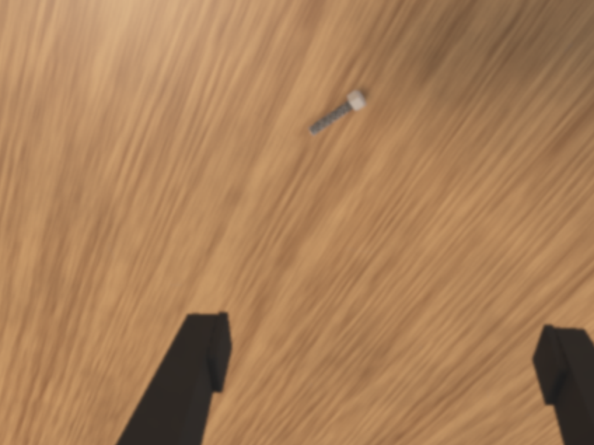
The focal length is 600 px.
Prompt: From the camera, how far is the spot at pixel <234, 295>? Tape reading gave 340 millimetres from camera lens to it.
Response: 340 millimetres

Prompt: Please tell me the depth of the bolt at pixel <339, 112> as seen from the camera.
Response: About 265 millimetres

